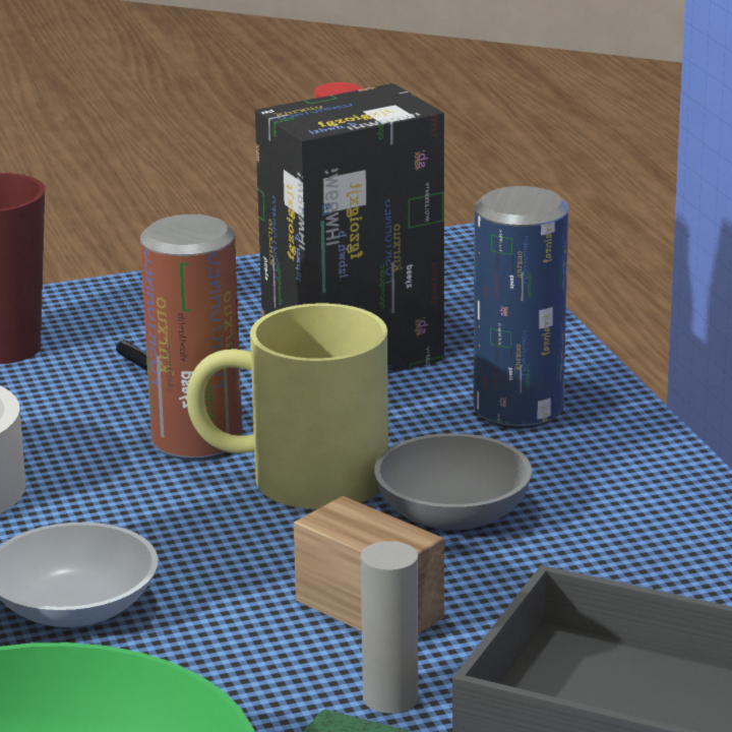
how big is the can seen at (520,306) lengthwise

~0.5 feet

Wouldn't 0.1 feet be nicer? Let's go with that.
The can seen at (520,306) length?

~0.5 feet

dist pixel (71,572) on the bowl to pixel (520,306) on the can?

~1 foot

